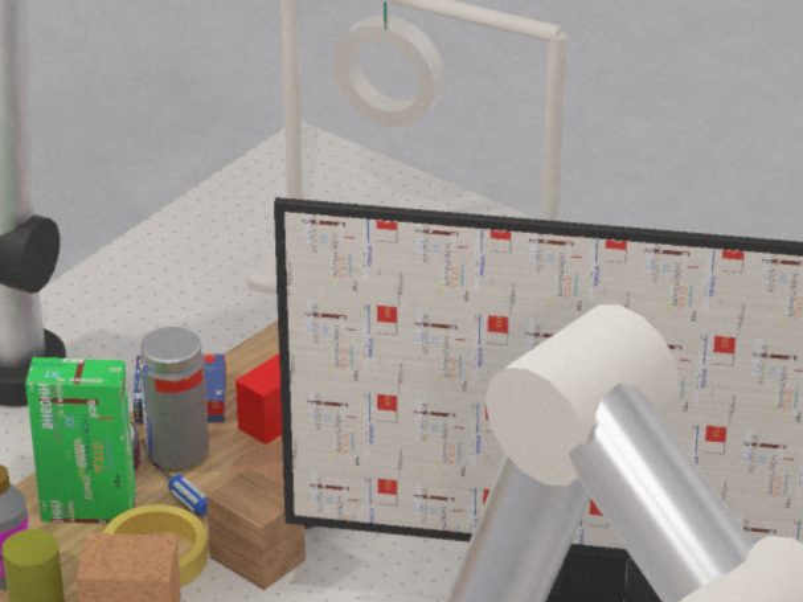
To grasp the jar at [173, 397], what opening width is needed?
About 0.06 meters.
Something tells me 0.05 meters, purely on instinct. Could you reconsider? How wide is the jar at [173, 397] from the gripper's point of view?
About 0.06 meters.
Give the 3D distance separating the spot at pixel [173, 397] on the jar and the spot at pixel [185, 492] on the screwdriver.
About 0.09 meters.
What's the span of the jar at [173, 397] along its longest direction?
About 0.14 meters.
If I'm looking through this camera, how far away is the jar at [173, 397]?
About 2.44 meters.
